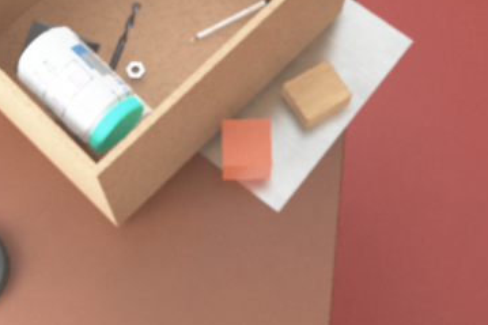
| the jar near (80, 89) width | 72 millimeters. |
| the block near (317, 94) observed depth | 1201 millimeters. |
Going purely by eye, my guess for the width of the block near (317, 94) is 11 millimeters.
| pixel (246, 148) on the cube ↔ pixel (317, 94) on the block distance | 118 millimeters. |
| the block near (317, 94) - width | 69 millimeters. |
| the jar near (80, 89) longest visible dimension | 135 millimeters. |
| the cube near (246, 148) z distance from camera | 1157 millimeters. |
